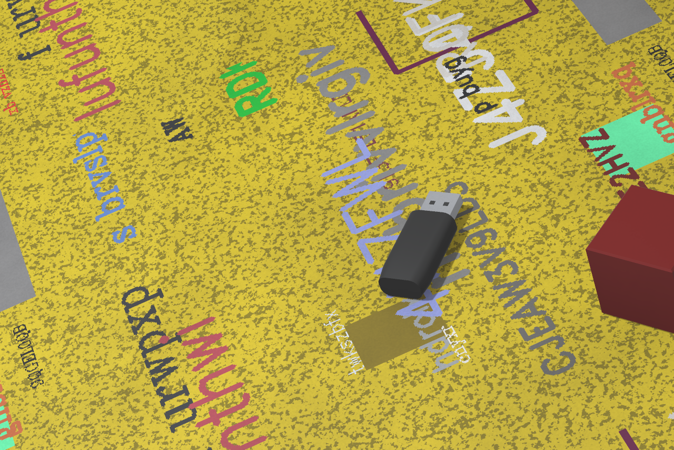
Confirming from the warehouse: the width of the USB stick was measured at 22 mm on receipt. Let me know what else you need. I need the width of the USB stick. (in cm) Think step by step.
True size = 2.2 cm, as given
Answer: 2.2 cm
